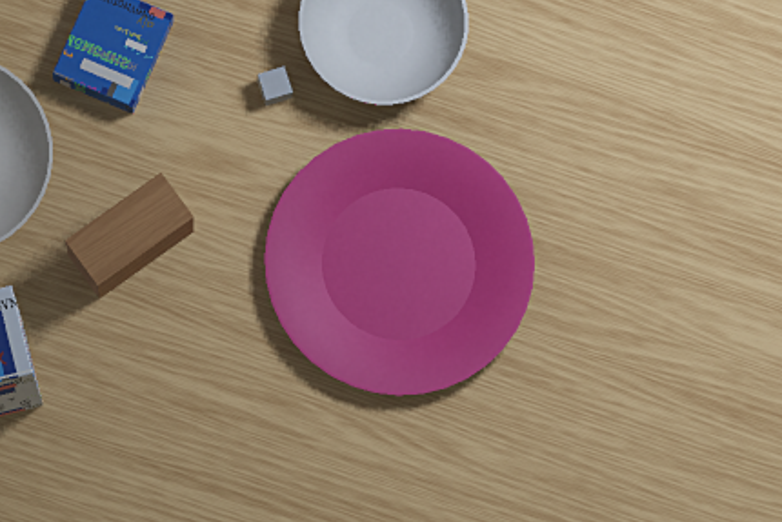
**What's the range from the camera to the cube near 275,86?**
It's roughly 263 centimetres from the lens.

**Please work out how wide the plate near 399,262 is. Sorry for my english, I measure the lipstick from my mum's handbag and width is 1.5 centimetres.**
About 22 centimetres across.

